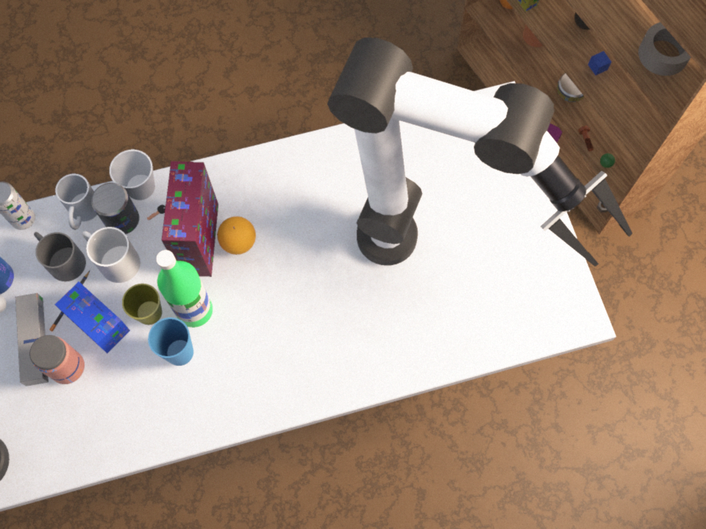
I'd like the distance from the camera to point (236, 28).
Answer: 9.3 ft
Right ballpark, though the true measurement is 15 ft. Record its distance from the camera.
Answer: 15 ft
